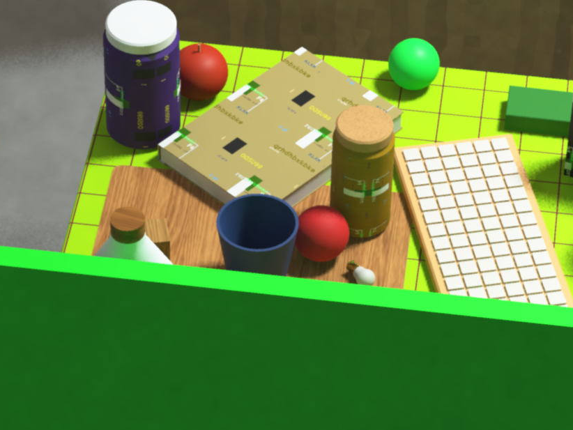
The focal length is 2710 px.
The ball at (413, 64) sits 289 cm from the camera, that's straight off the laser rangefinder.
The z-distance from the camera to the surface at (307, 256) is 272 cm.
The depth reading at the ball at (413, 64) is 289 cm.
